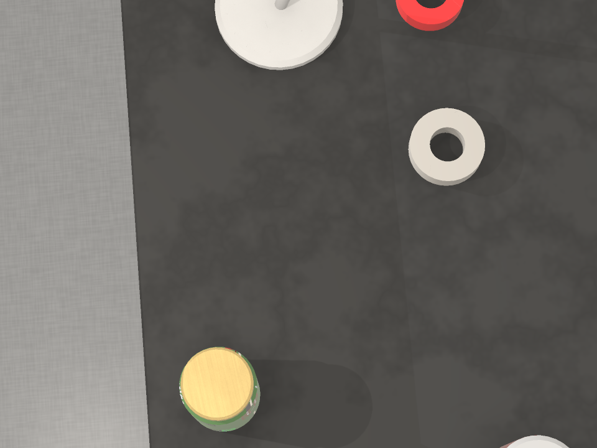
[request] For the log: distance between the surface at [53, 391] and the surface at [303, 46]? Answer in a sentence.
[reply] I get 0.9 meters.
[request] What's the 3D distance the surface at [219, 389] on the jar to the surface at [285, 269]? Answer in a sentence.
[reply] The distance is about 0.17 meters.
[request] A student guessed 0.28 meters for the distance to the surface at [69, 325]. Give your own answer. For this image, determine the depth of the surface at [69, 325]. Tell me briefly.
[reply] Looks like 2.15 meters.
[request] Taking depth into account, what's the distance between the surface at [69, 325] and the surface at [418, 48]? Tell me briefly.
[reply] Somewhere around 0.9 meters.
